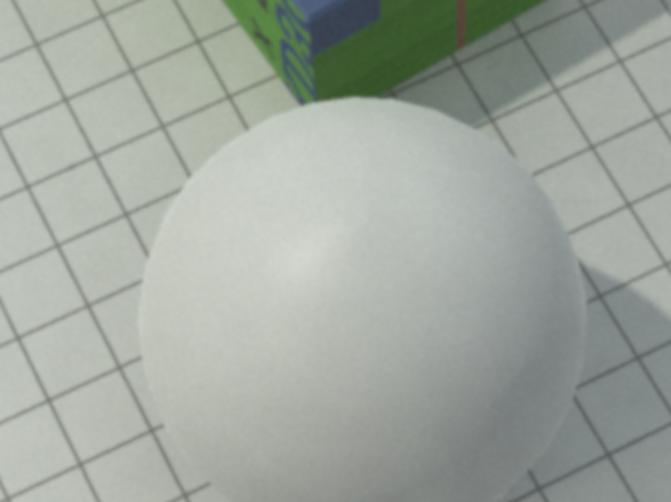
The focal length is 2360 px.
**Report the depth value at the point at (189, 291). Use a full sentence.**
The camera sees the point at (189, 291) at a depth of 33.2 cm.

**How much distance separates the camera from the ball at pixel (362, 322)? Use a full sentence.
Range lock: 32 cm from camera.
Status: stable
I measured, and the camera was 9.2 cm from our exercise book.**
The ball at pixel (362, 322) sits 32 cm from the camera.

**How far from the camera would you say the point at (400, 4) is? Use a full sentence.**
The range from the camera to the point at (400, 4) is 38.7 cm.

